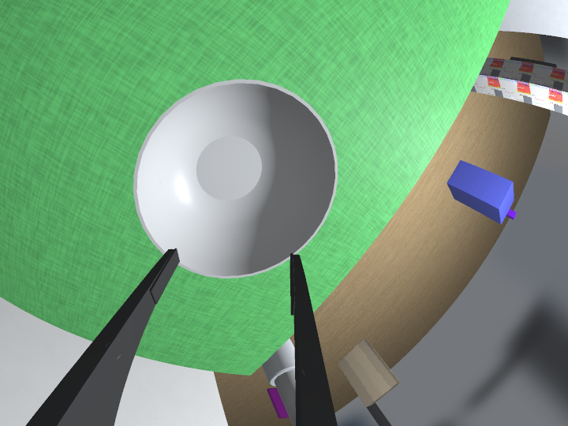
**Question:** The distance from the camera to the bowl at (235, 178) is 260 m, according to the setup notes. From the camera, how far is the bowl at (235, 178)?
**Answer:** That 260 m doesn't fit this picture. I'd estimate 265 millimetres.

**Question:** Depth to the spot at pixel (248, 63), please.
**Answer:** Its depth is about 219 millimetres.

